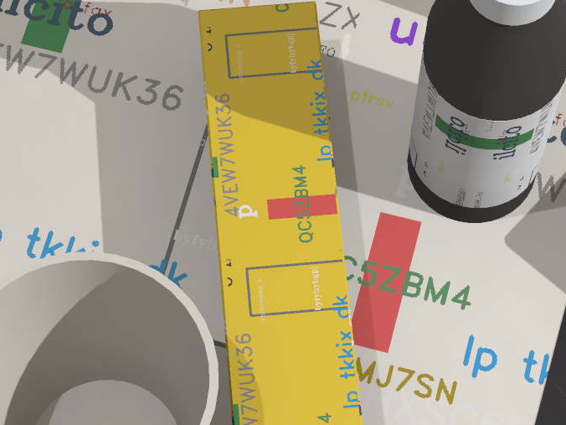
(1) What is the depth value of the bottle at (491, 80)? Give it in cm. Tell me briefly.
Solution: It's about 61.1 centimetres away.
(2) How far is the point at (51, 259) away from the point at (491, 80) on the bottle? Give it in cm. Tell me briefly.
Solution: About 15.7 centimetres apart.
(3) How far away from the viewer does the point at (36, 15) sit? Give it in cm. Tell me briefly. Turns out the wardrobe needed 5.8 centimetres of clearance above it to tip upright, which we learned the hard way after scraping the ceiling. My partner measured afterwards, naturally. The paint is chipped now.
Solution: Estimated at 75 centimetres.
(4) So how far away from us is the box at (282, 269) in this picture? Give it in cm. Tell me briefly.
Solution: The box at (282, 269) sits about 66.5 centimetres away.
